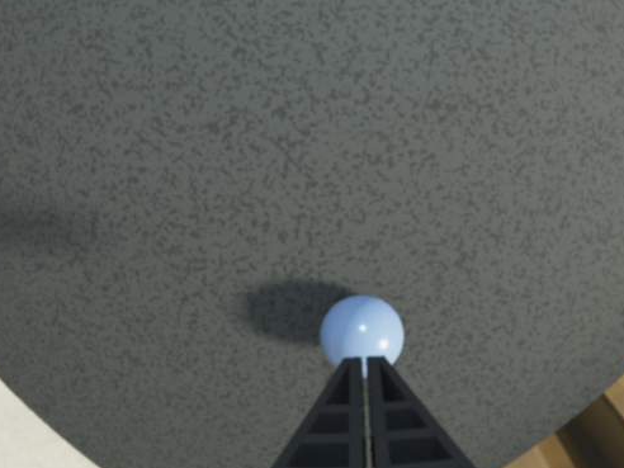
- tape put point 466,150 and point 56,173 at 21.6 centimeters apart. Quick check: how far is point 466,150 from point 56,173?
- 21.6 centimeters.
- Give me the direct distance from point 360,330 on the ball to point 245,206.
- 8 centimeters.
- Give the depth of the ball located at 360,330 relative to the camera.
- 17.6 centimeters.
